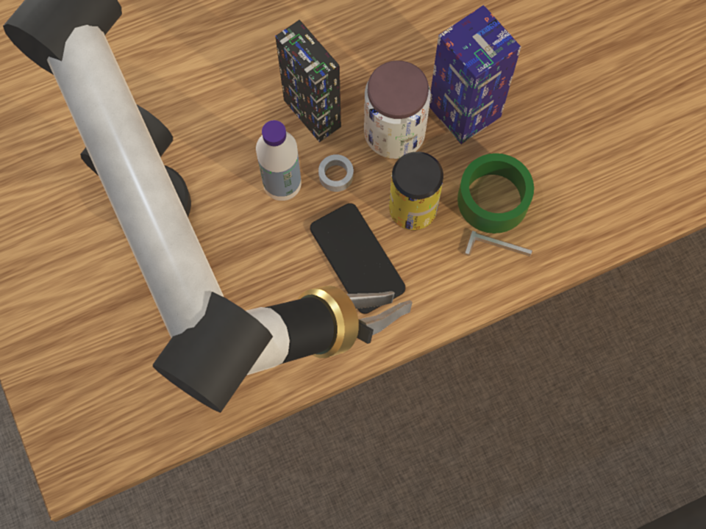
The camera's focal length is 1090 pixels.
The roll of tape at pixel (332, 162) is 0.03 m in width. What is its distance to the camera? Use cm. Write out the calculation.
Physical size = 3.0 cm, as given
Opposite edges: (318, 173), (352, 173)
Size in the image = 352 - 318 = 34 px
Depth = focal length * physical size / size in the image = 1090 * 3.0 / 34 = 96.2 cm
